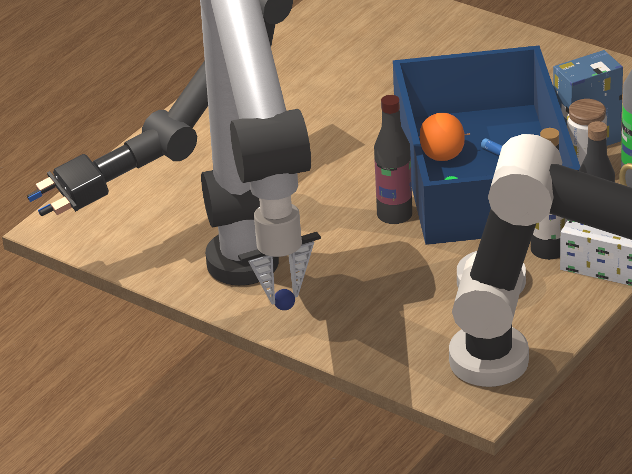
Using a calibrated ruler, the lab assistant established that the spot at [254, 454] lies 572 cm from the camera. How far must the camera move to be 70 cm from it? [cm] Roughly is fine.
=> That would be 502 cm.
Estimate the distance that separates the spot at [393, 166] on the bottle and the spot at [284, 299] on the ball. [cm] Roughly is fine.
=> Straight line: 59 cm.
